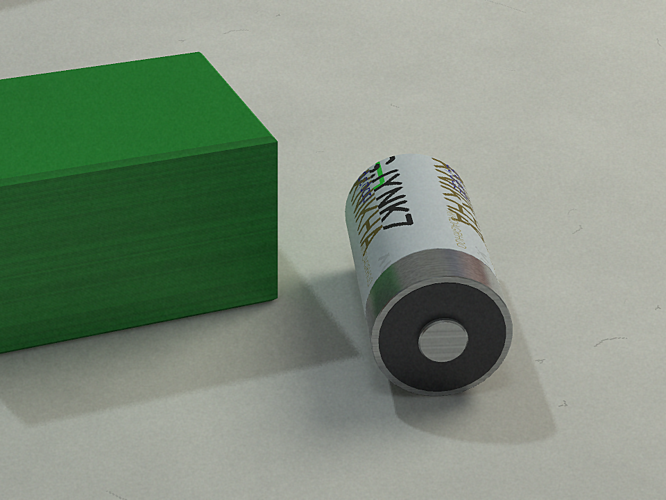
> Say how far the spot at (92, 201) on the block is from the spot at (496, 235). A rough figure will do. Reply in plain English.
approx 10 centimeters
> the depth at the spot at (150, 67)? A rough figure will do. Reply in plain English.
That's 34 centimeters.
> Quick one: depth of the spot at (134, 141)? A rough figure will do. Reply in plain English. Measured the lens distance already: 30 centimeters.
30 centimeters.
